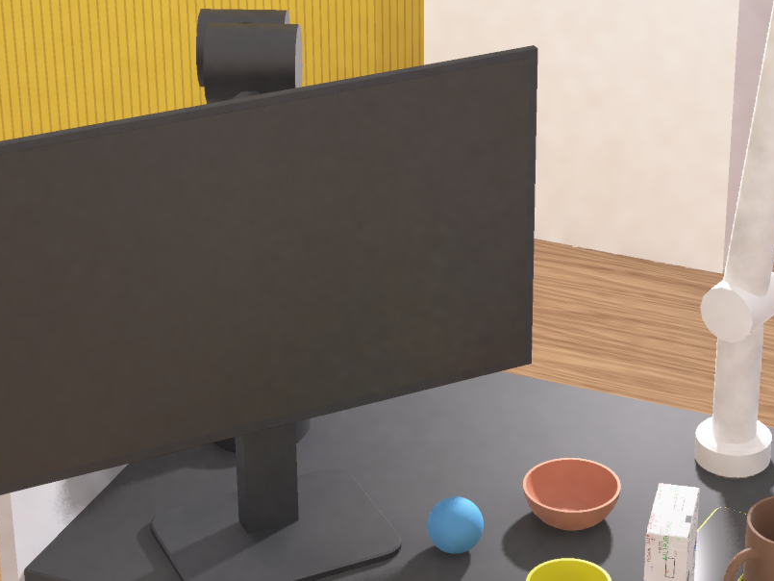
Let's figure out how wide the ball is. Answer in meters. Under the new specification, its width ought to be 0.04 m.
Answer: 0.06
